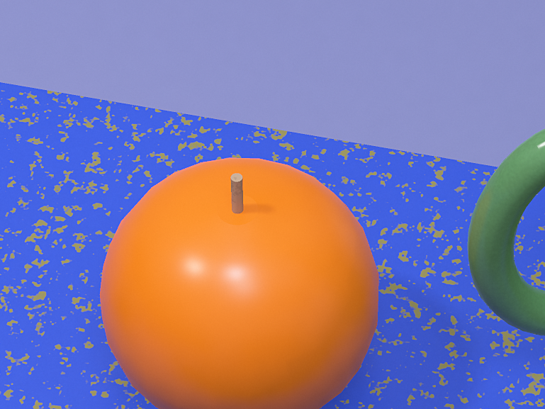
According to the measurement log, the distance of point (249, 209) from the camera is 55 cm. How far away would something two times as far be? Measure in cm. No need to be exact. 110 cm
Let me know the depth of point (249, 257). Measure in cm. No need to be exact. 54 cm
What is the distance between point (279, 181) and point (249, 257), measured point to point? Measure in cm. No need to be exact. 2 cm
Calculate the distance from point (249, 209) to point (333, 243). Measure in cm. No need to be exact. 2 cm
